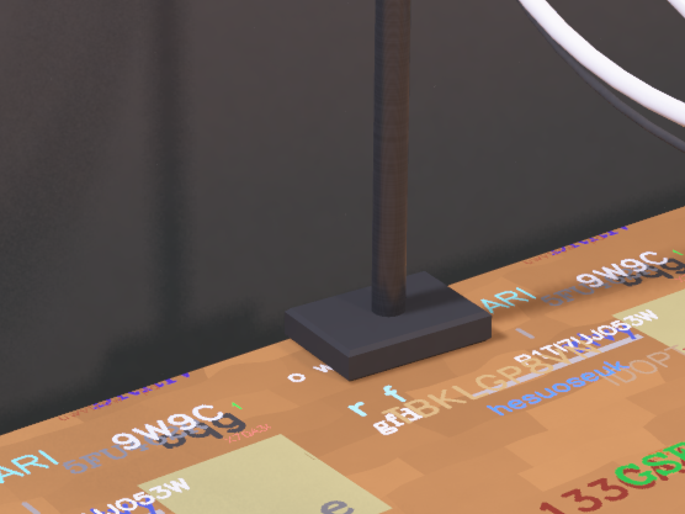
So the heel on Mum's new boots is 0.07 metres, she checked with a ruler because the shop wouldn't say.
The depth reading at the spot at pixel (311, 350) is 1.2 metres.
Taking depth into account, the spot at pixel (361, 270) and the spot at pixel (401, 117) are 0.23 metres apart.
